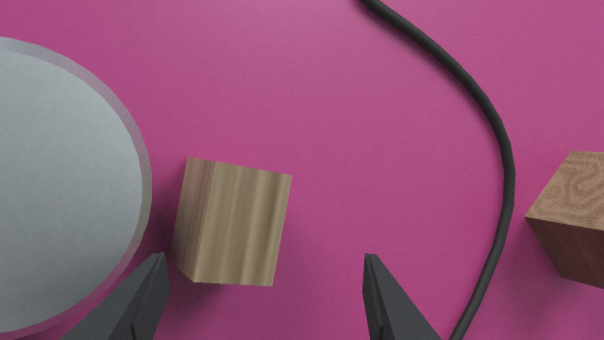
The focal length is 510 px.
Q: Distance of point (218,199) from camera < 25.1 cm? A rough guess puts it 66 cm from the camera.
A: Yes
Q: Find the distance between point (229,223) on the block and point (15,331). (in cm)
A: 7 cm
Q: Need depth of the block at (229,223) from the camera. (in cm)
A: 17.6 cm
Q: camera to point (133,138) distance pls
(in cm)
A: 15.5 cm
